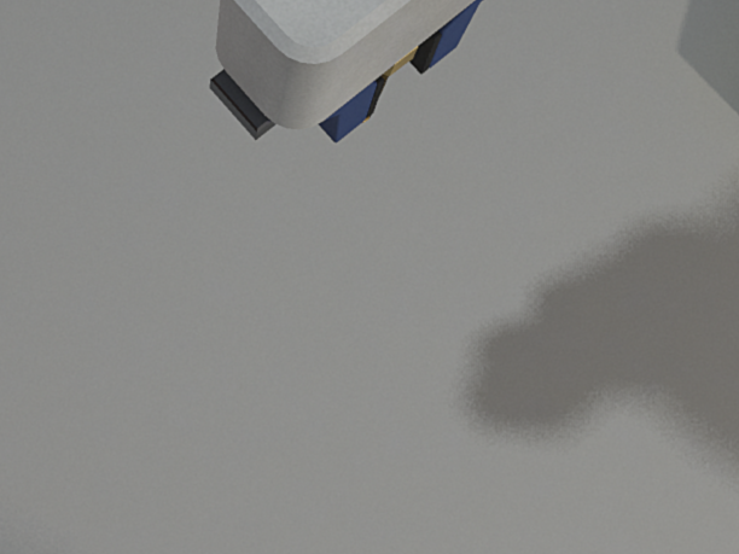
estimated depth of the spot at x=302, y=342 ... 0.71m
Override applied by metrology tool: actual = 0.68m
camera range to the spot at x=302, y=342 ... 0.68m
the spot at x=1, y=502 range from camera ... 0.65m
